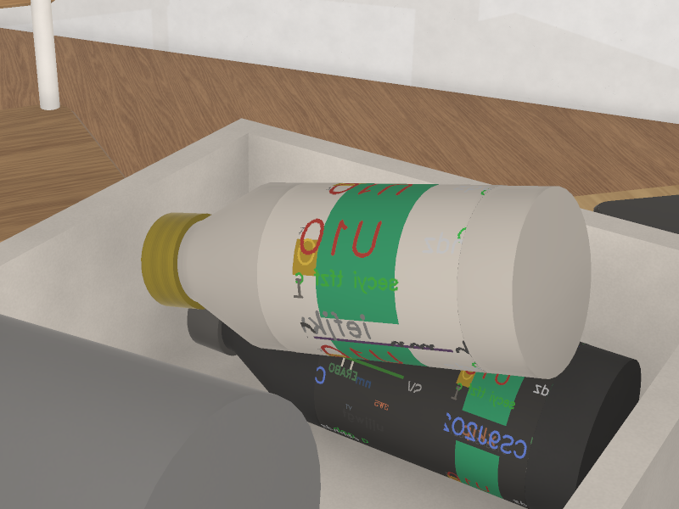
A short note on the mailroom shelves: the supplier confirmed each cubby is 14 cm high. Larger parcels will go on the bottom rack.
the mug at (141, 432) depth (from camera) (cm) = 23
